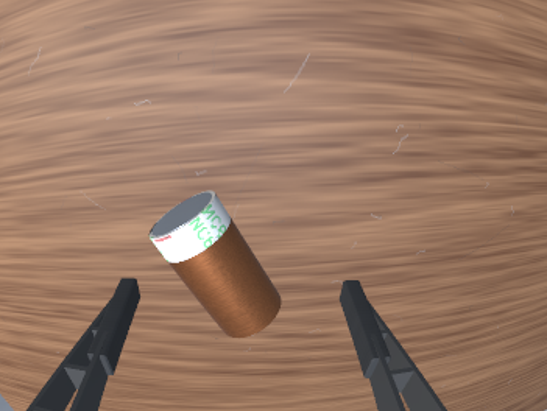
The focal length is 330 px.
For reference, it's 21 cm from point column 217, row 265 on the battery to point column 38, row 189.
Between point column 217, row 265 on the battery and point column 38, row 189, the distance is 21 cm.
